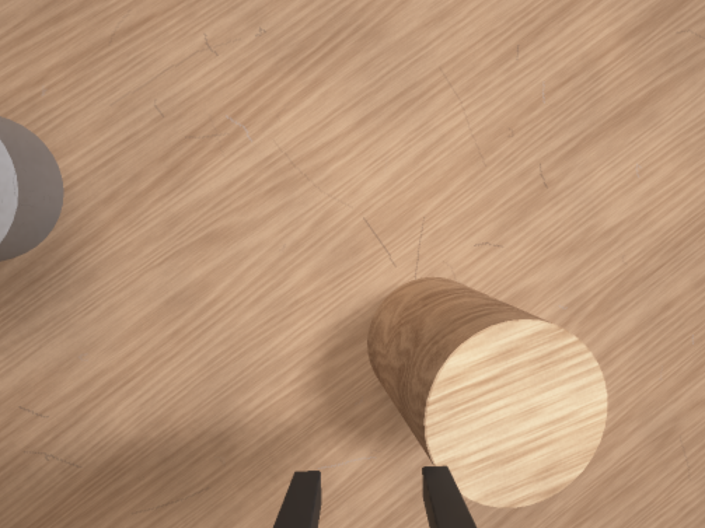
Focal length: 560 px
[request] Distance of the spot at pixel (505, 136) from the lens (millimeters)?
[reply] Maybe 235 mm.
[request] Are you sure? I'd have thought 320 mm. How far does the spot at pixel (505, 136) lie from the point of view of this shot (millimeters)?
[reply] That's 235 mm.
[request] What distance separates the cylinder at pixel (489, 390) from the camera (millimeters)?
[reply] It's 155 mm away.
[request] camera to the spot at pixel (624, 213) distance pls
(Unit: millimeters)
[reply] 248 mm.
